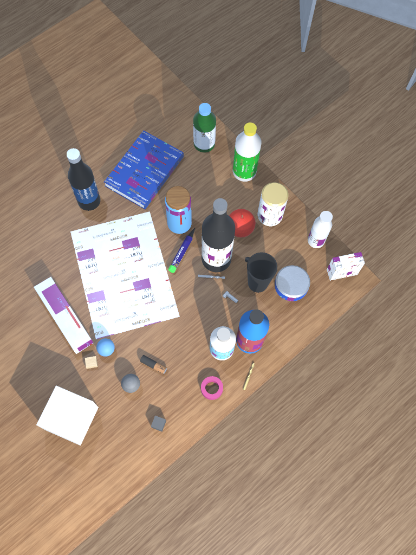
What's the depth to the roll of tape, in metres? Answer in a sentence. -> It's 1.52 meters away.
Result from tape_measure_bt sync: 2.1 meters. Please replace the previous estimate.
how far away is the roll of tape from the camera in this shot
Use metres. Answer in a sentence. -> The camera is 2.1 meters from the roll of tape.
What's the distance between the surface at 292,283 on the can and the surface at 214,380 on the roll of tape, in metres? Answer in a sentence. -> I get 0.42 meters.
